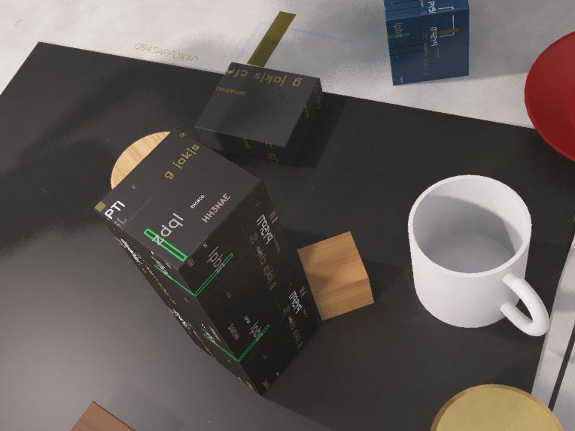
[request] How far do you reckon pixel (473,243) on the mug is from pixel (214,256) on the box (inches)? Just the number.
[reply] 9.8
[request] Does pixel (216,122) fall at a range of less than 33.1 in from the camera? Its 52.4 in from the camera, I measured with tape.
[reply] No
